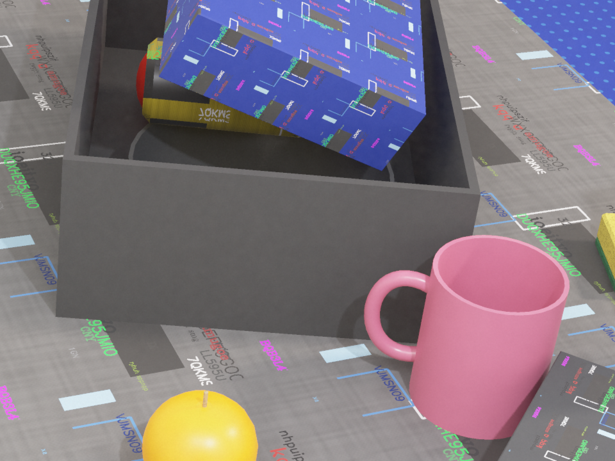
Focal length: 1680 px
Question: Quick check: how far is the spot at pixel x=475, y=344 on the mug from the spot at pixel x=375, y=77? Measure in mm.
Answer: 203

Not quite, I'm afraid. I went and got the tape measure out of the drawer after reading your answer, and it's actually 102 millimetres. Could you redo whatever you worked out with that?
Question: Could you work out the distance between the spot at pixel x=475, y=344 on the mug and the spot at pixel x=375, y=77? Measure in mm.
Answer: 102

